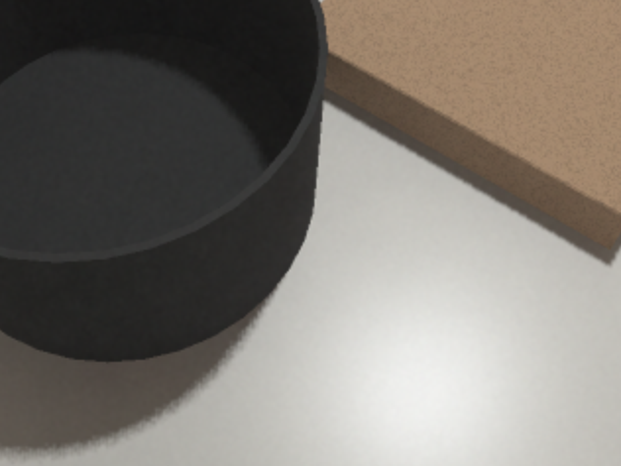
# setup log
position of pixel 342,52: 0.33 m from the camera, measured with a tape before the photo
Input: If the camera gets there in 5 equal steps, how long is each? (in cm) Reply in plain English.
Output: That comes to 6.6cm.
